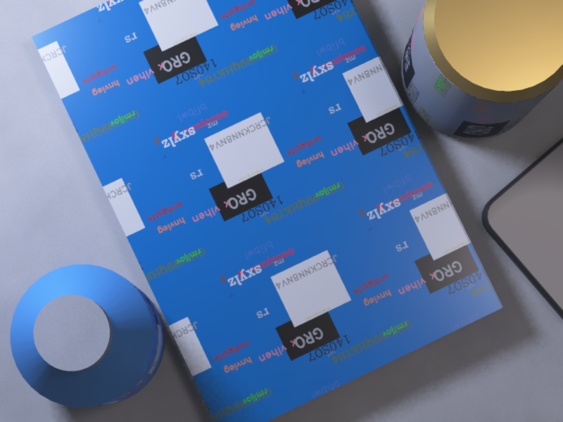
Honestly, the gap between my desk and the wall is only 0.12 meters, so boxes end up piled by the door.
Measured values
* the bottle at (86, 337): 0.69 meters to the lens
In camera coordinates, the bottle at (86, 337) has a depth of 0.69 meters.
